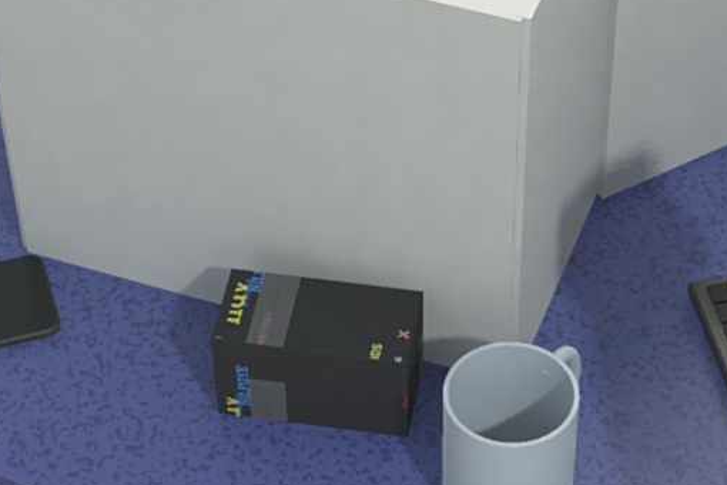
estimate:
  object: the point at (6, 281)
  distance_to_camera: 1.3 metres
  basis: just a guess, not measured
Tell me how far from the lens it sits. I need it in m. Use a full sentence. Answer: The distance between the lens and the point at (6, 281) is 1.74 metres.
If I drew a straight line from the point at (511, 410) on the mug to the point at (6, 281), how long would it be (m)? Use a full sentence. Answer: A string stretched from the point at (511, 410) on the mug to the point at (6, 281) would measure 0.39 metres.
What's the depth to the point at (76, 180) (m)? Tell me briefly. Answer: The point at (76, 180) is at a depth of 1.7 metres.
